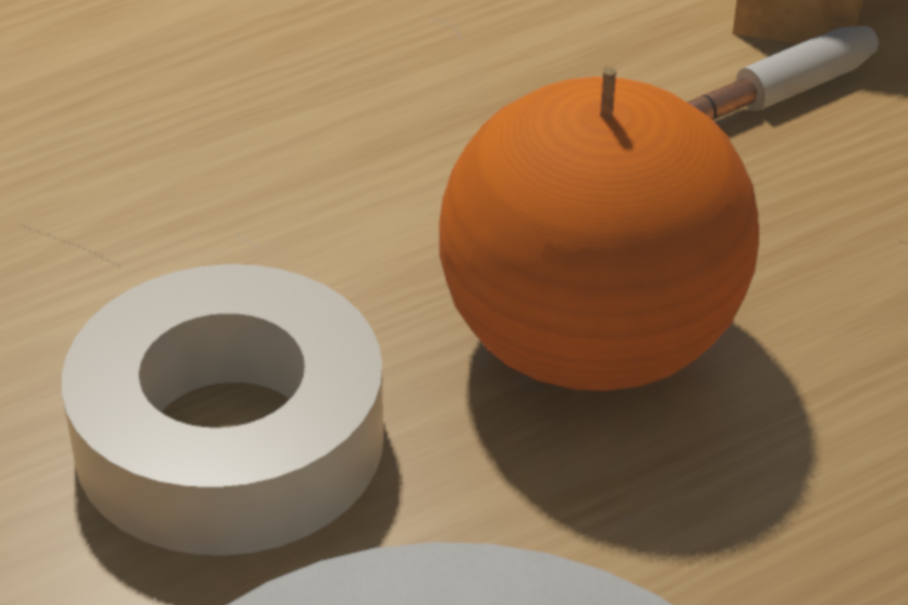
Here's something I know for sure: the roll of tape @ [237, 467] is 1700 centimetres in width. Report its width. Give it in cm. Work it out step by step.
1700 centimetres can't be right, so I'll go by the picture.
Depth ≈ 37.4 cm
Edges: (68, 425), (382, 394)
Size in the image = √((382 - 68)² + (425 - 394)²) = 316 px
Focal length ≈ 1990 px
True size = depth · size in the image / focal length = 37.4 · 316 / 1990 = 5.9 cm
